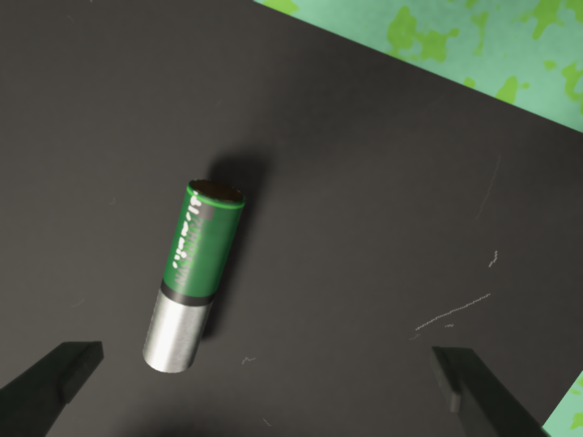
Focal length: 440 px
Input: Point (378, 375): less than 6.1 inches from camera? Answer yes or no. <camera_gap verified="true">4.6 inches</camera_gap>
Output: yes
